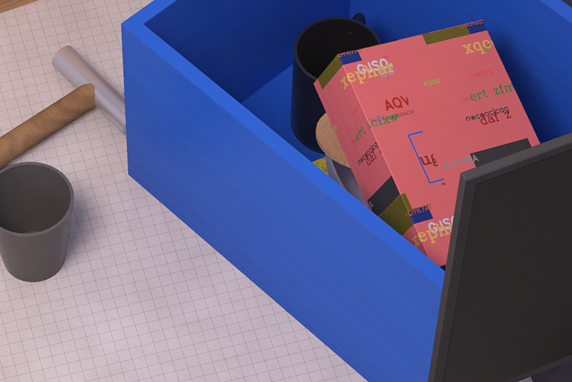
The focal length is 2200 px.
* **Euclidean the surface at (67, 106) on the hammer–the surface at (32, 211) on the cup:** 0.13 m
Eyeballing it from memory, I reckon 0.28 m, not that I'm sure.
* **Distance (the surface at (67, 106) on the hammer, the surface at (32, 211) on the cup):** 0.13 m
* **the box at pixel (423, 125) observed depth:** 1.88 m
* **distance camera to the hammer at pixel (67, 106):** 2.1 m
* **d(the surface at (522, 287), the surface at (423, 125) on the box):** 0.25 m
